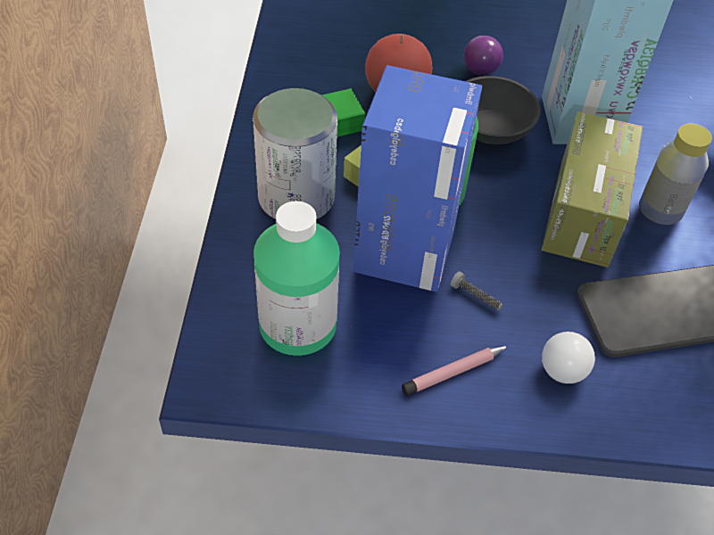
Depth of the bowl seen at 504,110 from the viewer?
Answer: 960 millimeters
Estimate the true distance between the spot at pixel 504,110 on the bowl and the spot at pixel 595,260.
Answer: 213 millimeters
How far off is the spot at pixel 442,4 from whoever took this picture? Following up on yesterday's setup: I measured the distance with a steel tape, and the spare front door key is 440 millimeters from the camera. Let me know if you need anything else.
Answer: 1082 millimeters
